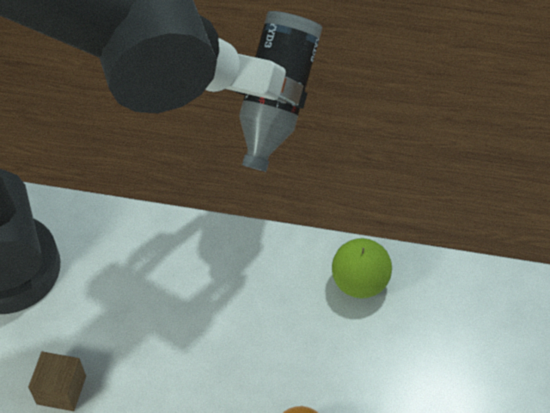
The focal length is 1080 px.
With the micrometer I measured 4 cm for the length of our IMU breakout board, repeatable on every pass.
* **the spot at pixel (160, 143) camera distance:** 233 cm
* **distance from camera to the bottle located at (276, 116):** 126 cm
